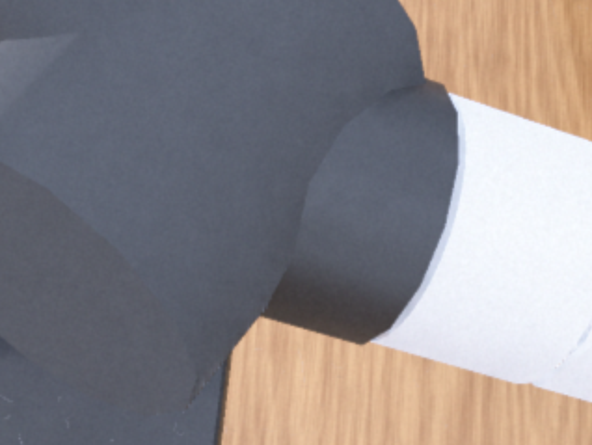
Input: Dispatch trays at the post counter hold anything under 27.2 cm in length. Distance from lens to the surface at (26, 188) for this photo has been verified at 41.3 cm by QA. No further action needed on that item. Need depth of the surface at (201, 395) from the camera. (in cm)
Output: ~93.9 cm
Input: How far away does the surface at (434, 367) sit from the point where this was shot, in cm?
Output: ~174.8 cm
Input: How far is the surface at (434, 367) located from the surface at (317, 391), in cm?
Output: ~12.6 cm
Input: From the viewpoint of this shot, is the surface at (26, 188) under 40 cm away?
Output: No
